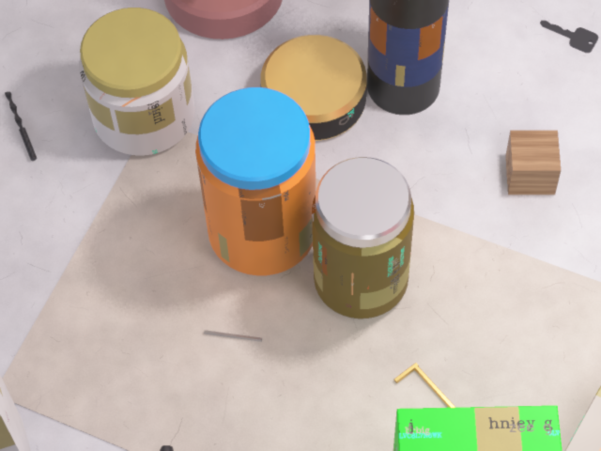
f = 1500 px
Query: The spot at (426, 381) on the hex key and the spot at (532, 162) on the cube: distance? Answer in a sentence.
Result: They're about 190 mm apart.
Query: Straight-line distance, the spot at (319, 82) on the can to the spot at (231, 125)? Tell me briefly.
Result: Roughly 165 mm in a straight line.
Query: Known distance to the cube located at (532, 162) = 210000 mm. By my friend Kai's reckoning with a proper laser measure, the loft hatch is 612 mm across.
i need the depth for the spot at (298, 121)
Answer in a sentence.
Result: That's 1044 mm.
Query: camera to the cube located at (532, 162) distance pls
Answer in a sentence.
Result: Roughly 1147 mm. The 210000 mm figure must have the wrong number or unit.
